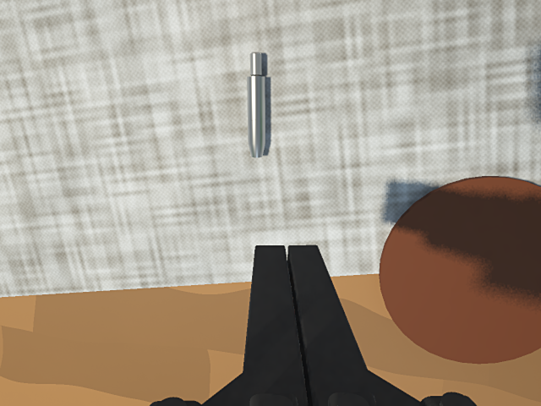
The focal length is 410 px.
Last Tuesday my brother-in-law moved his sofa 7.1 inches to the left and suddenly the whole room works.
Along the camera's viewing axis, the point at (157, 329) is 9.7 inches out.
